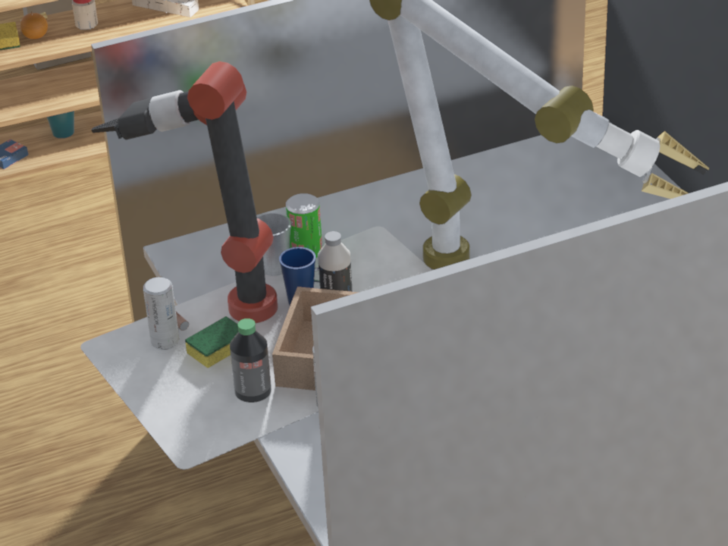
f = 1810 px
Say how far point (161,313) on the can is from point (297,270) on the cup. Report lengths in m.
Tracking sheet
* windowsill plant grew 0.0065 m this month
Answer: Point (161,313) on the can and point (297,270) on the cup are 0.27 m apart.
